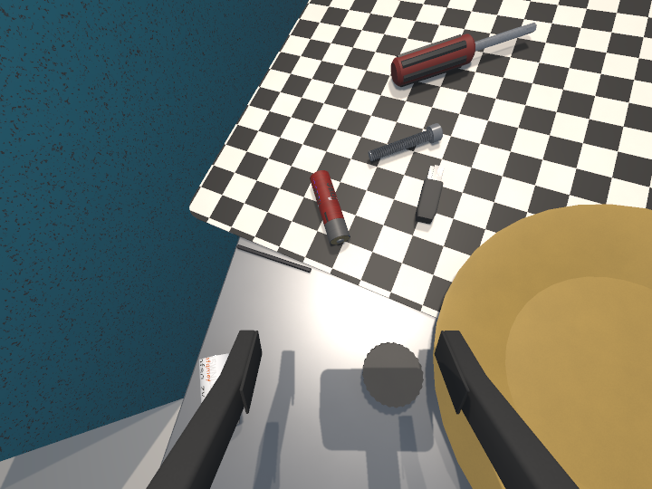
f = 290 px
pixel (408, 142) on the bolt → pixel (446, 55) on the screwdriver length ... 92 mm.
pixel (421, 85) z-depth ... 288 mm.
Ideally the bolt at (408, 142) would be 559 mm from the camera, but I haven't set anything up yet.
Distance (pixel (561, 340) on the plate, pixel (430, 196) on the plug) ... 138 mm.
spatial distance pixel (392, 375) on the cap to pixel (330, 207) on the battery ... 137 mm.
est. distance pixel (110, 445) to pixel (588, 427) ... 1141 mm.
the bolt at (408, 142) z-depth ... 259 mm.
